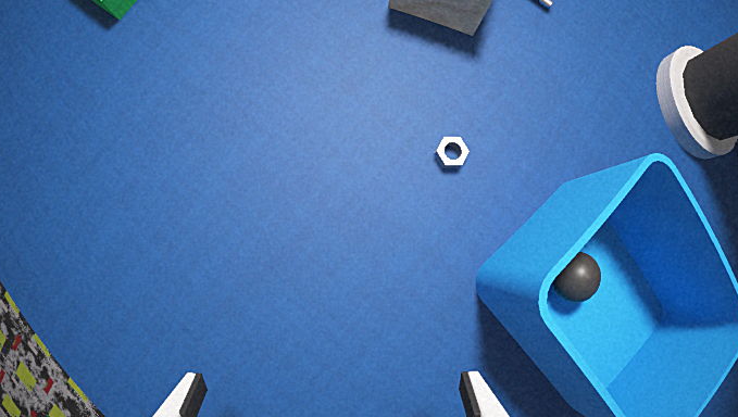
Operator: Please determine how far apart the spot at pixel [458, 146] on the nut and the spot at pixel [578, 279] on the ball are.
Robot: My estimate is 9.9 centimeters.
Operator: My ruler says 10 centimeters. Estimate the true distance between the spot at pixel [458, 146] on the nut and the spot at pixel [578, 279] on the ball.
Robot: I get 10 centimeters.
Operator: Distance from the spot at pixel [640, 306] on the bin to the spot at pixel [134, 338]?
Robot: Straight line: 32.7 centimeters.
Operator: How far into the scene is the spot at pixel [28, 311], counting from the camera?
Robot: 20.2 centimeters from the camera.
